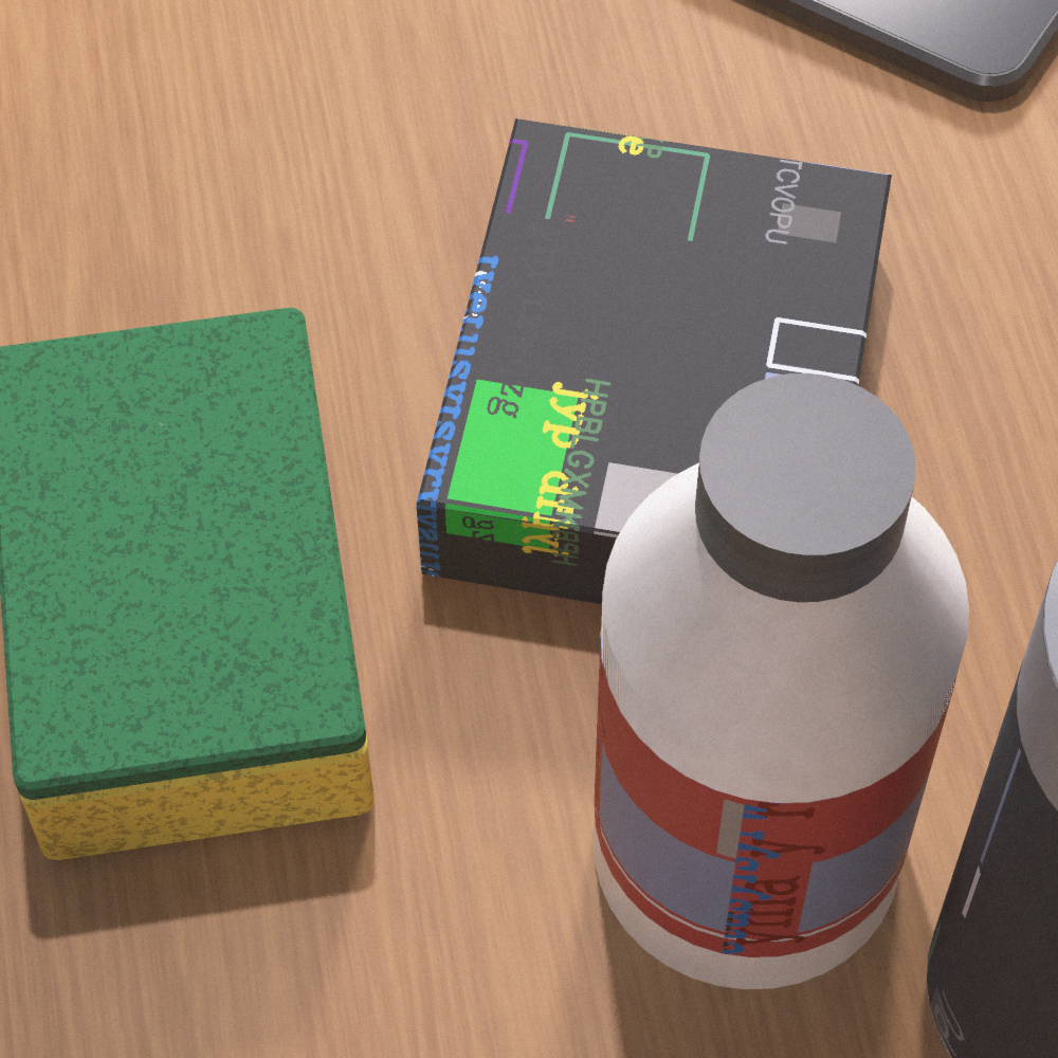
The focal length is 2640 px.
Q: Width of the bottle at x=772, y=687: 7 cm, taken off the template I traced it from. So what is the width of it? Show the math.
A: Actual size: about 7.0 cm (from the question)
Answer: 7.0 cm
